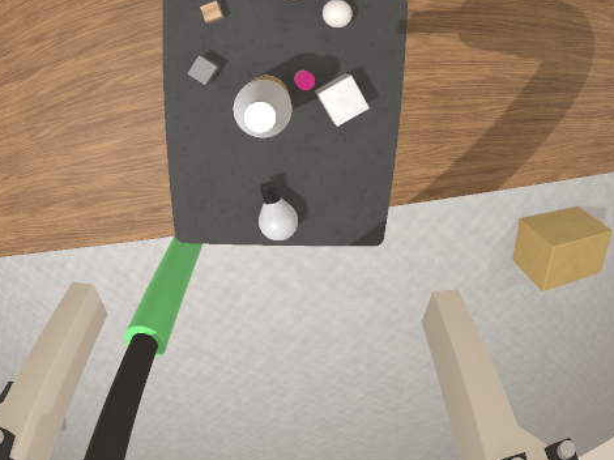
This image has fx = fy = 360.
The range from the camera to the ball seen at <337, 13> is 15.8 in.
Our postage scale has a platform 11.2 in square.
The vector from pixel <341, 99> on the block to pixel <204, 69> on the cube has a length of 7.3 in.
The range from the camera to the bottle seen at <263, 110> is 12.7 in.
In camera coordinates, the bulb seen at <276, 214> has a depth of 20.1 in.
